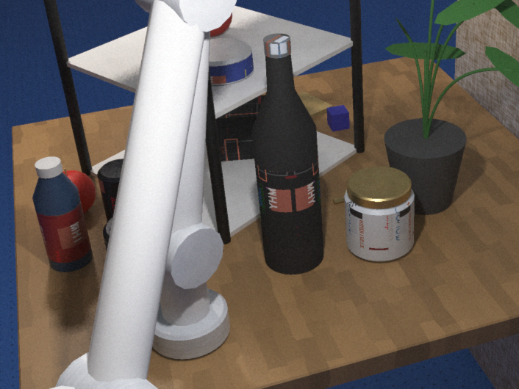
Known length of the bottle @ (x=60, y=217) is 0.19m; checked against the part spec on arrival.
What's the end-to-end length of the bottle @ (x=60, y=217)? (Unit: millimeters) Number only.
190
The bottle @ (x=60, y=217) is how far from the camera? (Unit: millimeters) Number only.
1308
